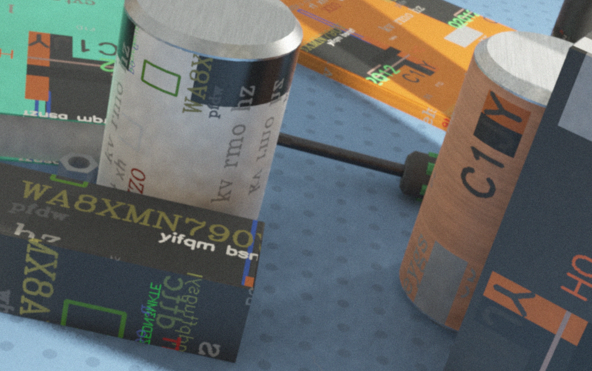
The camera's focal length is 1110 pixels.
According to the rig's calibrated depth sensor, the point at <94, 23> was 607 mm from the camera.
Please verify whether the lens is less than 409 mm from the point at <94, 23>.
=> No
